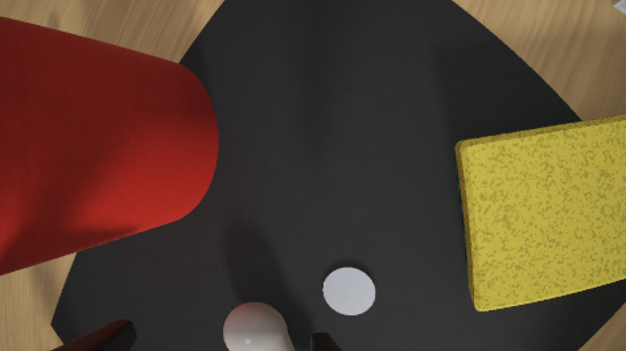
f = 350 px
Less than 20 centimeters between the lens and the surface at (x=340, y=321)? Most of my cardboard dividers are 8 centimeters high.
yes
